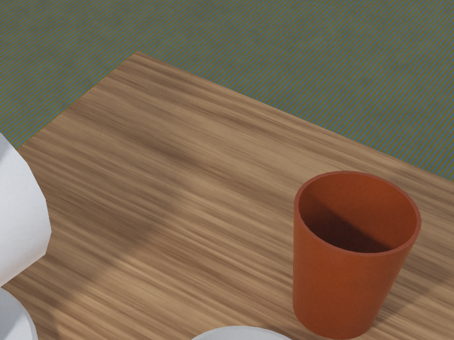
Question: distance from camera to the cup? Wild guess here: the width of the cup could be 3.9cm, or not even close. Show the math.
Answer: Actual size ≈ 7.6 cm
Edge pixels: (293, 228), (395, 278)
Apparent size = sqrt((395 - 293)^2 + (278 - 228)^2) = 114 px
Focal length ≈ 1110 px
Depth = focal length * actual size / apparent size = 1110 * 7.6 / 114 = 74.0 cm
